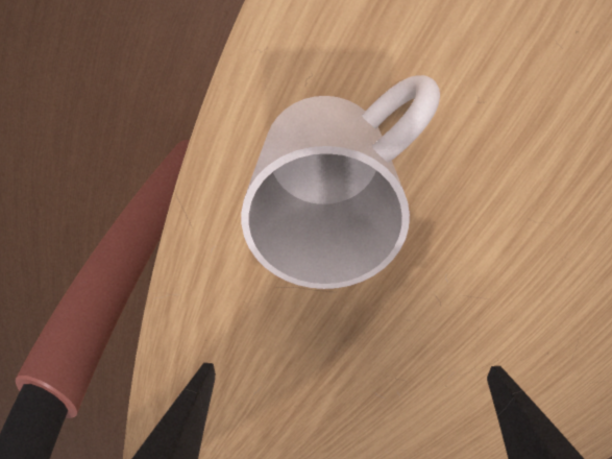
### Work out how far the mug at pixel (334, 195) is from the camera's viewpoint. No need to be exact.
around 0.23 m

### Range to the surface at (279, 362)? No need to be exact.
around 0.33 m

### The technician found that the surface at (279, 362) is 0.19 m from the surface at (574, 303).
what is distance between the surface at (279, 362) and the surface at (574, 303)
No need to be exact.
0.19 m

